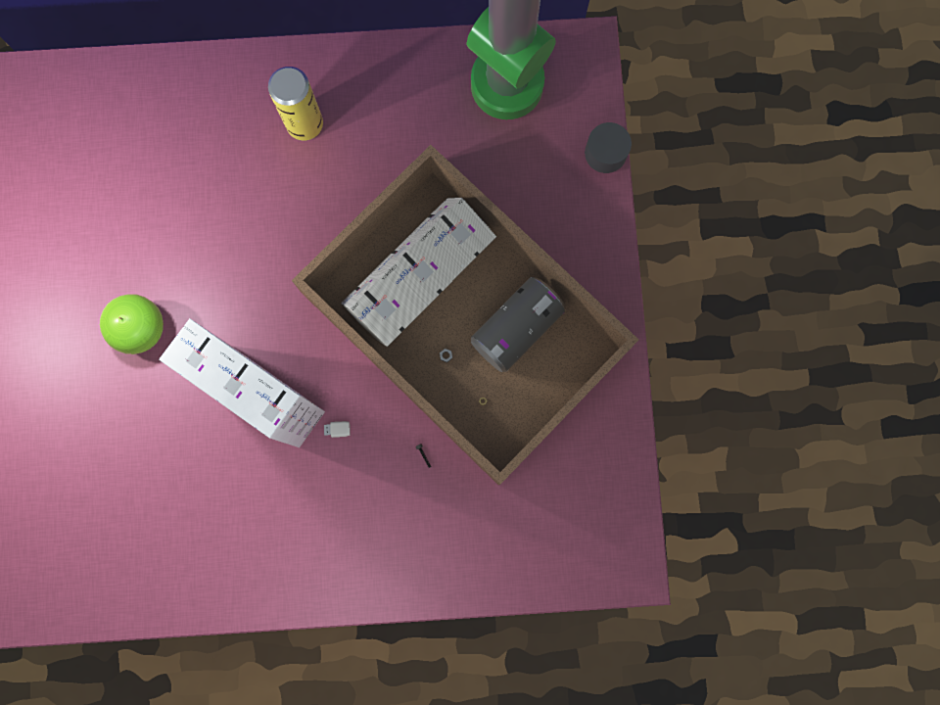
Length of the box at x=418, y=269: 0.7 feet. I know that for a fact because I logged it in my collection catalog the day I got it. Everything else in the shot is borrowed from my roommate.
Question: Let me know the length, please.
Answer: 0.7 feet

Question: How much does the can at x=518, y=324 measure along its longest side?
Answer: ~0.4 feet

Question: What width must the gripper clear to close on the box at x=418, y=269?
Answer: ~0.3 feet

